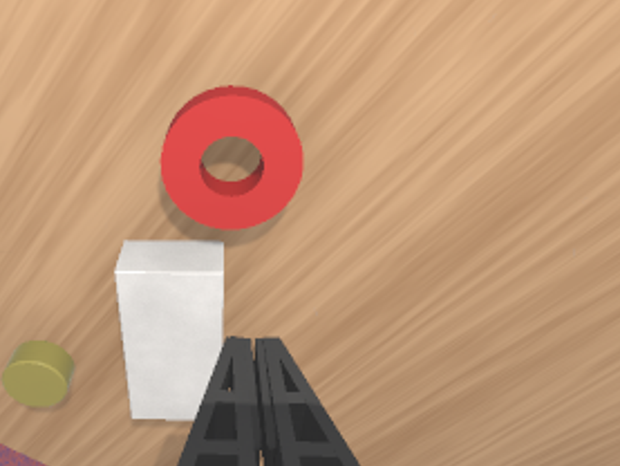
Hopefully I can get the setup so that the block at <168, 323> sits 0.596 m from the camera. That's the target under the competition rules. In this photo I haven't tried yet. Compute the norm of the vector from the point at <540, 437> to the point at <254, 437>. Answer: Approx. 0.39 m.
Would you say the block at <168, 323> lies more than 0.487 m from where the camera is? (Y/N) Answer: N.
